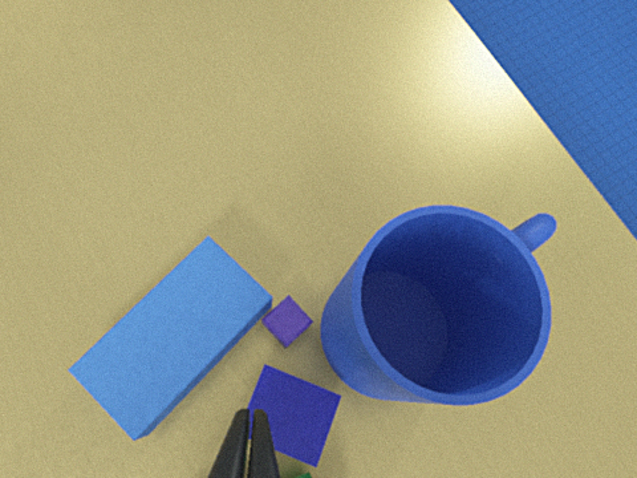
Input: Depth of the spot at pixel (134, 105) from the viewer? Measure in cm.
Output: 28.9 centimetres.
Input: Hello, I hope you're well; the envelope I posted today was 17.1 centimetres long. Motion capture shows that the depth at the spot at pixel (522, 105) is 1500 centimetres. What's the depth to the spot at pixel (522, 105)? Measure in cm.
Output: That 1500 centimetres doesn't fit this picture. I'd estimate 31.4 centimetres.
